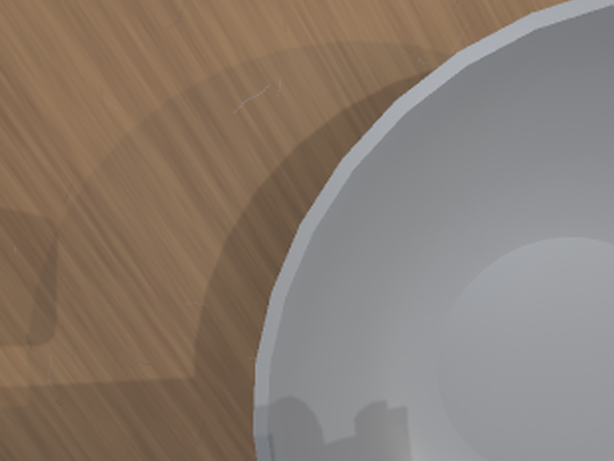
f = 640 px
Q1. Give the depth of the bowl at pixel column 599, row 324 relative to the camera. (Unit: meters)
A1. 0.179 m

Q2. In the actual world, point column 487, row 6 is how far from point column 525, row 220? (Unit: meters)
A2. 0.055 m

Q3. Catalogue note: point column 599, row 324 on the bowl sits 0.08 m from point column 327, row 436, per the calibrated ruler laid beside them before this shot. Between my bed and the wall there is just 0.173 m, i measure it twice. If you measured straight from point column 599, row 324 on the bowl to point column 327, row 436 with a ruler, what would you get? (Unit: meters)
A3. 0.08 m

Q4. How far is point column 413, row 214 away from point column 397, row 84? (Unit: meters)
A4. 0.035 m

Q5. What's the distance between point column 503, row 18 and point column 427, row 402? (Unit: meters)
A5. 0.1 m

